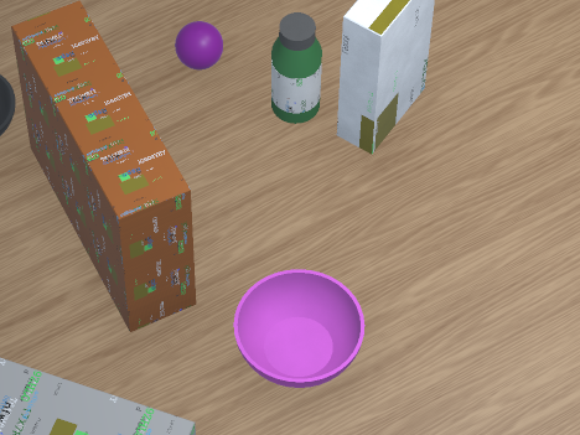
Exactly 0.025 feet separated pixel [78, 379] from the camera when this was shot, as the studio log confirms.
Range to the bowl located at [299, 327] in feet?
5 feet
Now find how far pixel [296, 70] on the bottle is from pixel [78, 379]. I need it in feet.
1 foot
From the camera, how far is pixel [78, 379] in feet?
About 5 feet, going by the photo. Is 0.025 feet a typo?
